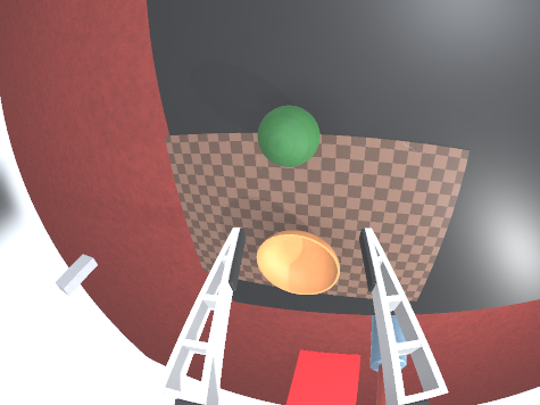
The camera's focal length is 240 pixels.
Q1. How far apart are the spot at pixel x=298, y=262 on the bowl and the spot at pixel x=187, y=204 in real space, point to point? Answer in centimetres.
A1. Approximately 19.6cm.

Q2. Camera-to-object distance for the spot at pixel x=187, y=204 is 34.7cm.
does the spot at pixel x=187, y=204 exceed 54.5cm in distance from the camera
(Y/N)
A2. N.

